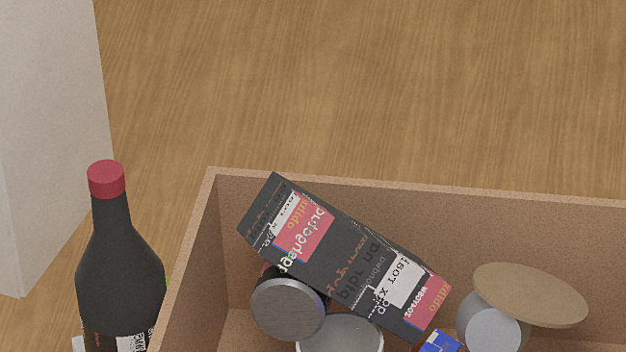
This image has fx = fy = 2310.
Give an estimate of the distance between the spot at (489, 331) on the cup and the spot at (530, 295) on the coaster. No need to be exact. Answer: A straight line from the spot at (489, 331) on the cup to the spot at (530, 295) on the coaster would be 5 centimetres long.
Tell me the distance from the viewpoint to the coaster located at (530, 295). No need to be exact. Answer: In camera coordinates, the coaster located at (530, 295) has a depth of 197 centimetres.
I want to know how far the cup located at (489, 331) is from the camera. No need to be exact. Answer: Relative to the camera, the cup located at (489, 331) sits at a depth of 195 centimetres.
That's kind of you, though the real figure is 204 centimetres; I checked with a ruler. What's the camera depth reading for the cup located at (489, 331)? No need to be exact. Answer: The cup located at (489, 331) has a depth from the camera of 204 centimetres.
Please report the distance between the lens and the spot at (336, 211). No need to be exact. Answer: The depth of the spot at (336, 211) is 210 centimetres.
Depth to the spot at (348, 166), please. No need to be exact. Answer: The spot at (348, 166) is at a depth of 243 centimetres.
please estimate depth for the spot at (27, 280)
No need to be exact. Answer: The depth of the spot at (27, 280) is 230 centimetres.
